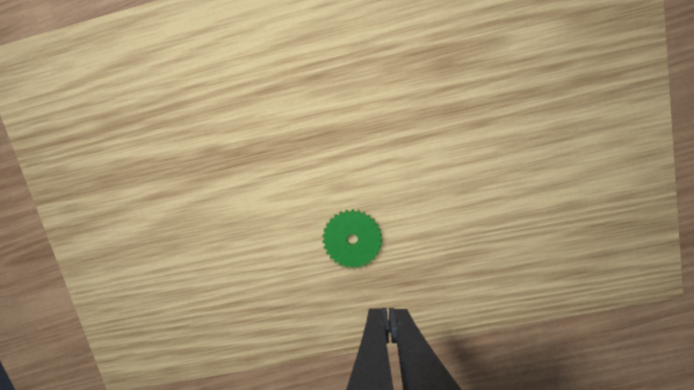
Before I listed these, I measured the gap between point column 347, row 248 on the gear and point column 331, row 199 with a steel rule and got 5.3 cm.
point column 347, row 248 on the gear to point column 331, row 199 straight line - 5.3 cm
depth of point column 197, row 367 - 37.8 cm
